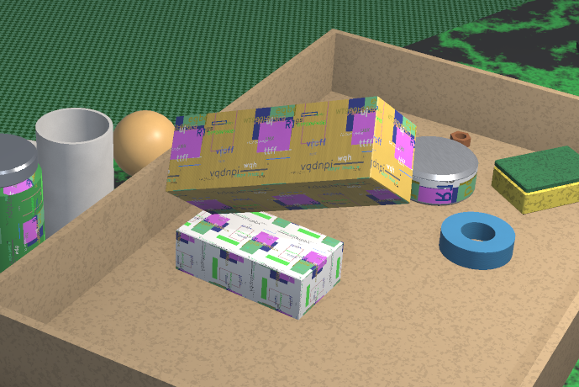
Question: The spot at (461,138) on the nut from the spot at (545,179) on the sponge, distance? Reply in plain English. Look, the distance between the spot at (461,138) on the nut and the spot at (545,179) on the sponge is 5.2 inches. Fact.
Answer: It comes to 5.2 inches.

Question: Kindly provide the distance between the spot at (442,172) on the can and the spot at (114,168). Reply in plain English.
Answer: I get 11.8 inches.

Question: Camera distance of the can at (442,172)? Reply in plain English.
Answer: The depth is 45.3 inches.

